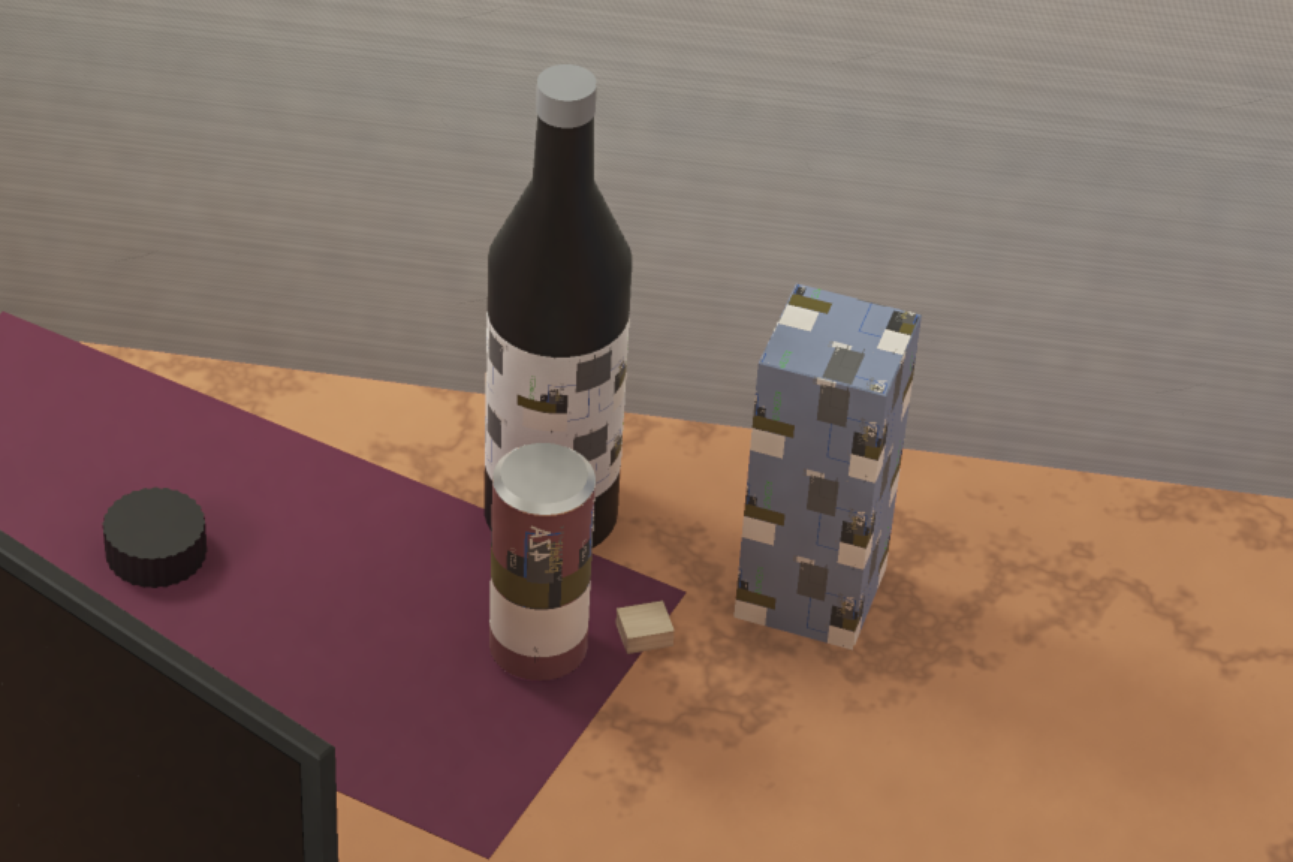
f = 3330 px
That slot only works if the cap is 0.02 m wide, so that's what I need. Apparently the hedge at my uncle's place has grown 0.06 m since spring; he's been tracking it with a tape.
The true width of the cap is 0.06 m.
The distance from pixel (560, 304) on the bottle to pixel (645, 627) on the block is 0.19 m.
